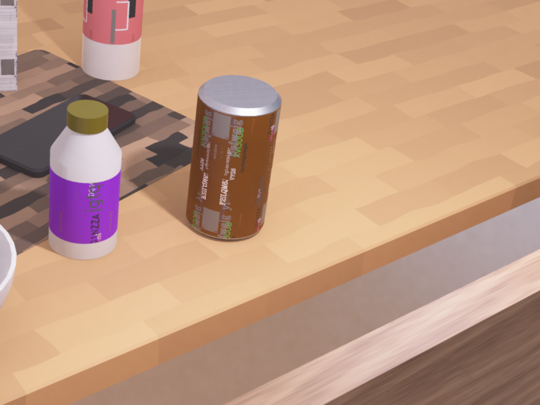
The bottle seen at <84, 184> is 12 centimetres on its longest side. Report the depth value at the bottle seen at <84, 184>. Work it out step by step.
Physical size = 12.0 cm (from the question)
Endpoints: (83, 259), (87, 100)
Apparent size = sqrt((87 - 83)^2 + (259 - 100)^2) = 159 px
Focal length: about 1050 px
Depth = focal length * physical size / apparent size = 1050 * 12.0 / 159 = 79.2 cm
